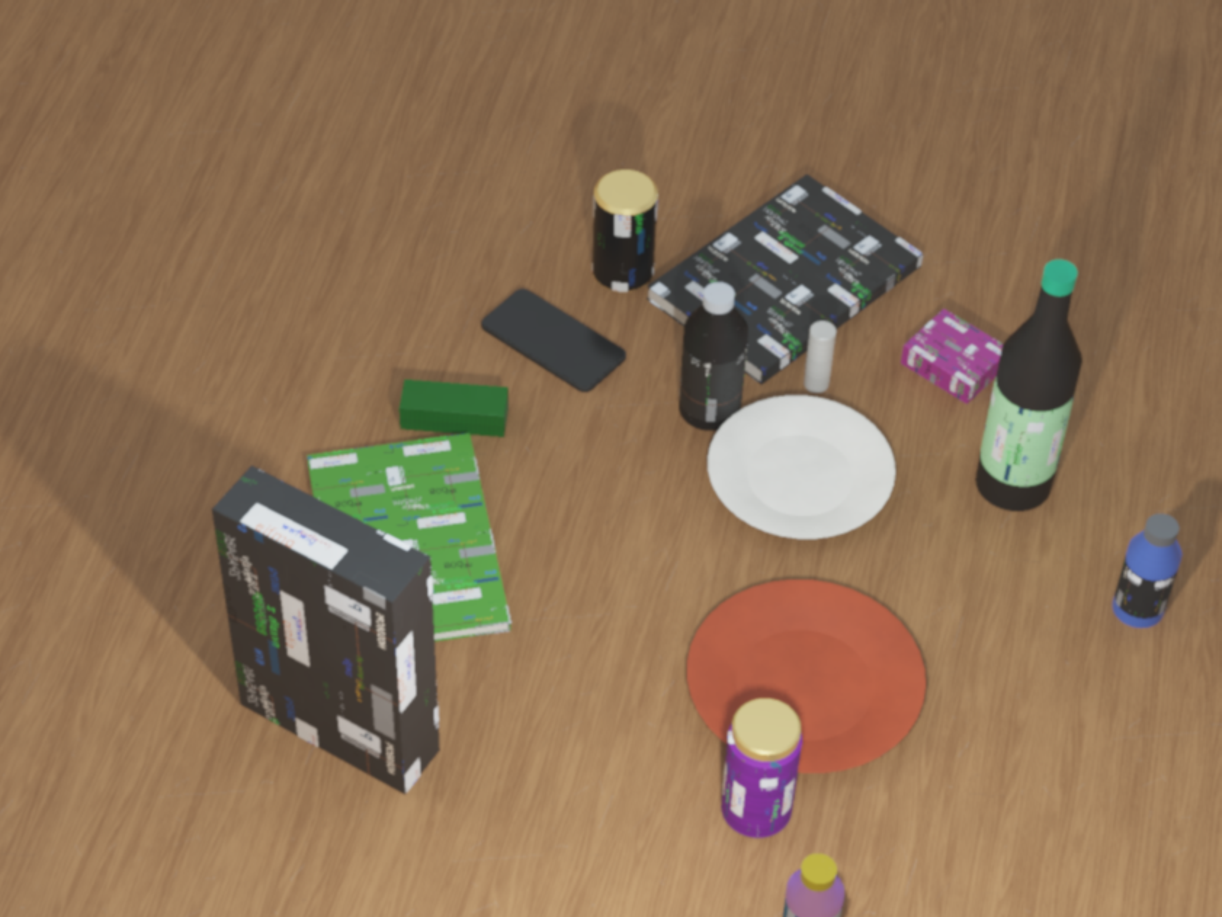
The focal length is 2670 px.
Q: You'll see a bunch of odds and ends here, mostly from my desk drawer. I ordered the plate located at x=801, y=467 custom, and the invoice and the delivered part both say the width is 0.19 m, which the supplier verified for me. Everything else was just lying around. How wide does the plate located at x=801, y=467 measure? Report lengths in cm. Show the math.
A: Actual span ~ 19.0 cm (as stated)
There's nothing to calculate: the width is 19.0 cm.
